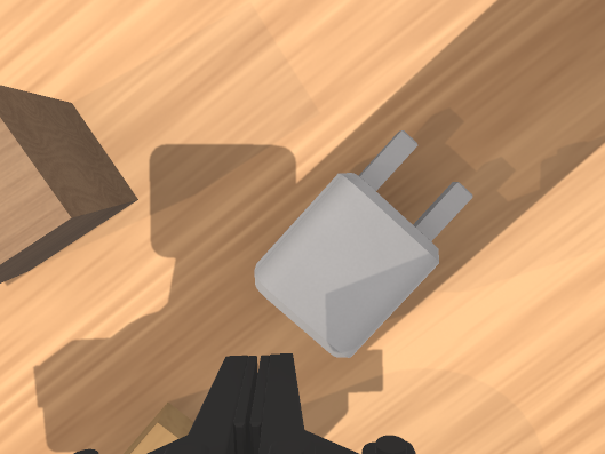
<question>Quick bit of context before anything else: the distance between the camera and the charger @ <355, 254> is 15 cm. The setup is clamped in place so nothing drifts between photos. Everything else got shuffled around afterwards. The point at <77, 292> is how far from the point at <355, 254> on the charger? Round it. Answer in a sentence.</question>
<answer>The straight-line distance between the point at <355, 254> on the charger and the point at <77, 292> is 10 cm.</answer>
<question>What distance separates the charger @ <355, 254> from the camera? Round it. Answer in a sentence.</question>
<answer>The charger @ <355, 254> is at a depth of 15 cm.</answer>
